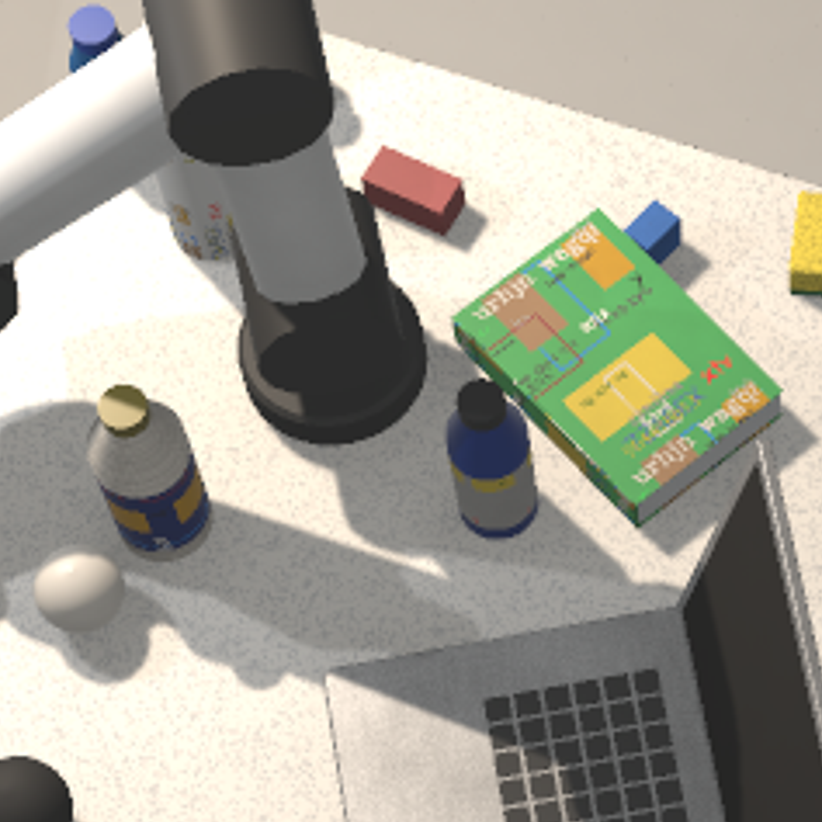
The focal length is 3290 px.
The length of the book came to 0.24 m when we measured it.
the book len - 0.24 m
